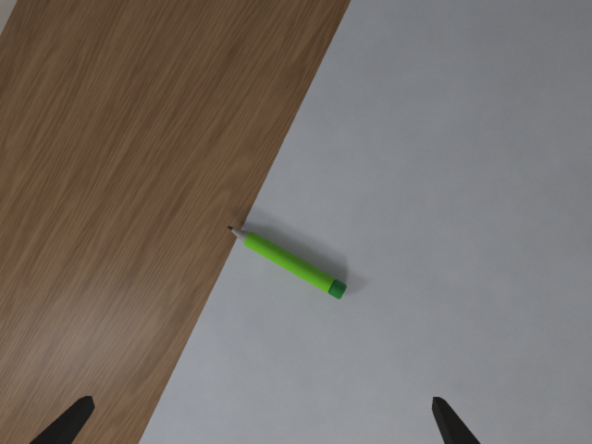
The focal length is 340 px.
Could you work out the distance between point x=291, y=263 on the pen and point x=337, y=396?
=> I'd say 0.087 meters.
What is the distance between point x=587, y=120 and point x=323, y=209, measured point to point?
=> The distance is about 0.148 meters.
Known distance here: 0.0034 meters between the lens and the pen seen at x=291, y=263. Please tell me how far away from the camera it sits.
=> I think there's been a mix-up: it looks like 0.21 meters, not 0.0034 meters.
